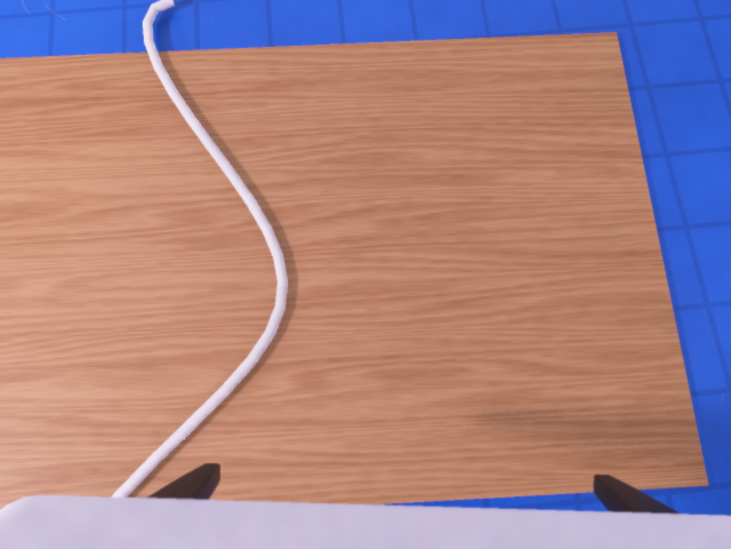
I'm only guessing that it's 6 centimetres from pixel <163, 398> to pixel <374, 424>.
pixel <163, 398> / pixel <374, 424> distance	9 centimetres
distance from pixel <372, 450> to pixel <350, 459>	1 centimetre
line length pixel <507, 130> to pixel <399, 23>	8 centimetres
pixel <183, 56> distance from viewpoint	27 centimetres
